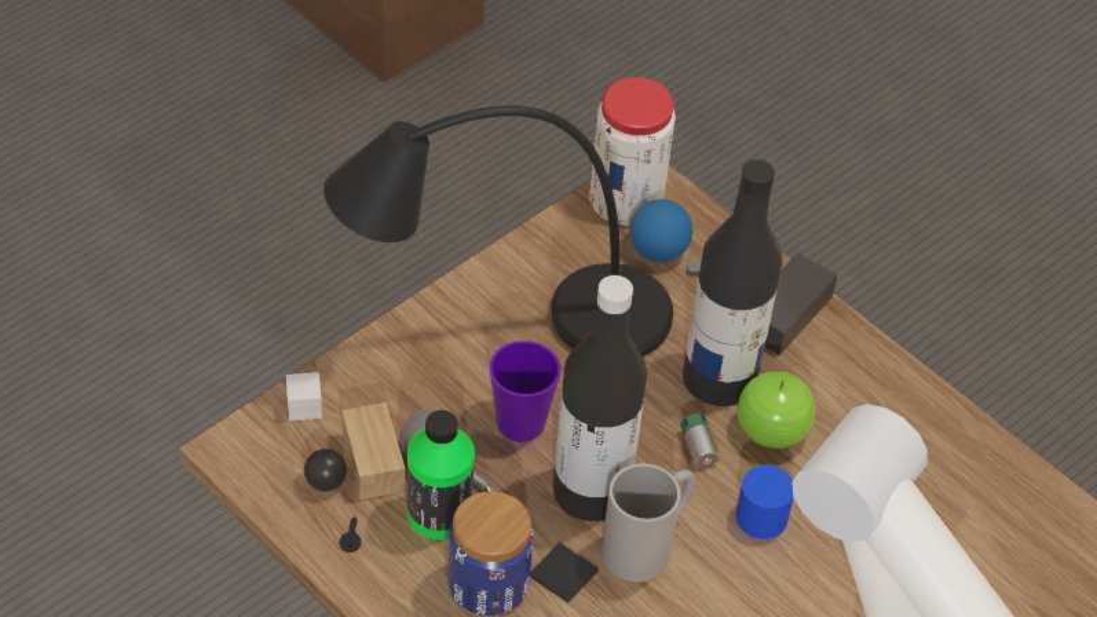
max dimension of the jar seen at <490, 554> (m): 0.12
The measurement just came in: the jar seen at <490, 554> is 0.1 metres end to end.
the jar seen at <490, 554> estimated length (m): 0.1
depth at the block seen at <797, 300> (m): 1.94
